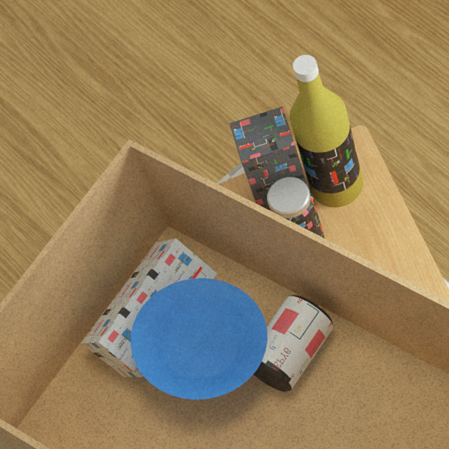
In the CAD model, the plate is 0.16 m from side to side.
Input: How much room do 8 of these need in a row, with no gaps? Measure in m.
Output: 1.28 m
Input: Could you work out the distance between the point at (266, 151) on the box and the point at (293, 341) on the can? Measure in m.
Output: 0.23 m
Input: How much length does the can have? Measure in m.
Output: 0.11 m
